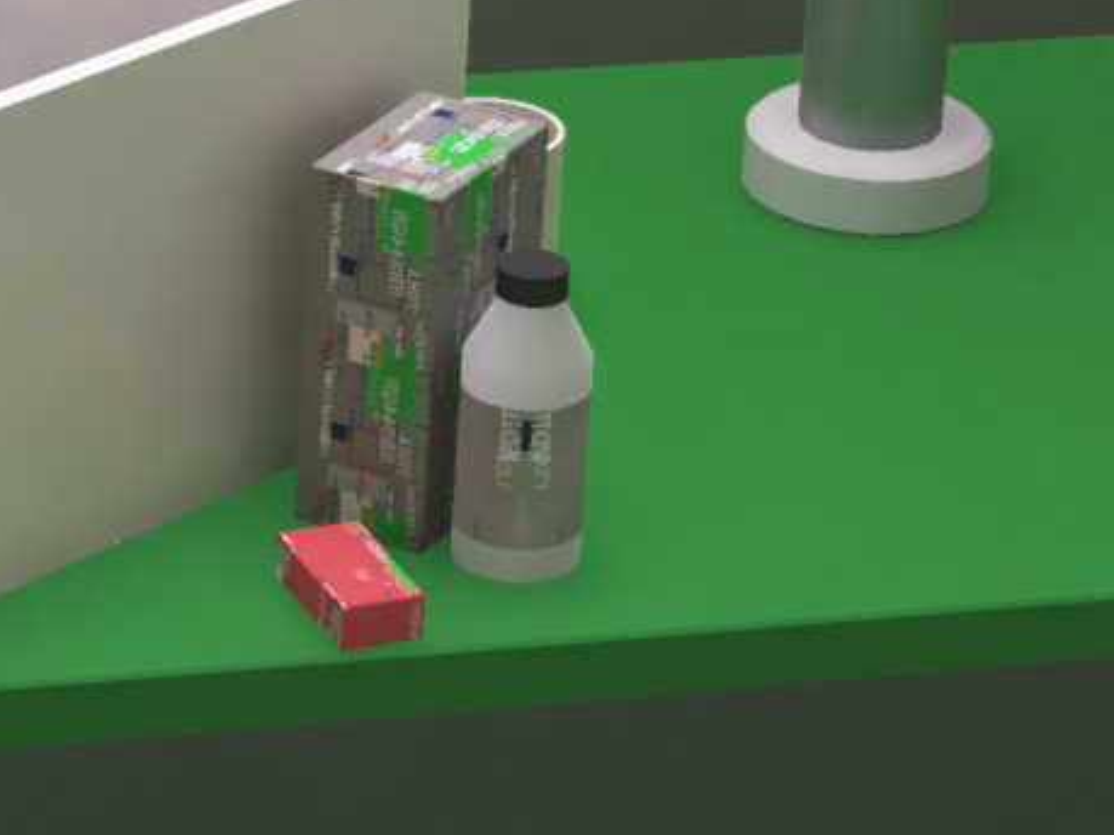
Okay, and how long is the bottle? Approximately 0.14 meters.
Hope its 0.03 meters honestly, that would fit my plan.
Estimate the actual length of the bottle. Approximately 0.14 meters.
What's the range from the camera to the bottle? Approximately 2.64 meters.
